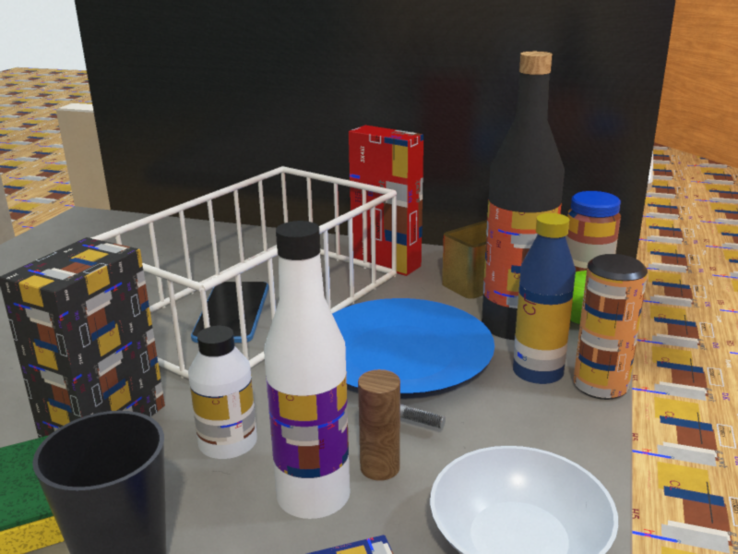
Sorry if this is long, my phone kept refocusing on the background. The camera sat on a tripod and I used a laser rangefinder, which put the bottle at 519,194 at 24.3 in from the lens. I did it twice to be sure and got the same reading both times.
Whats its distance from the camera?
The answer is 24.3 in.
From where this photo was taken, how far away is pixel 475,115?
Depth: 34.8 in.
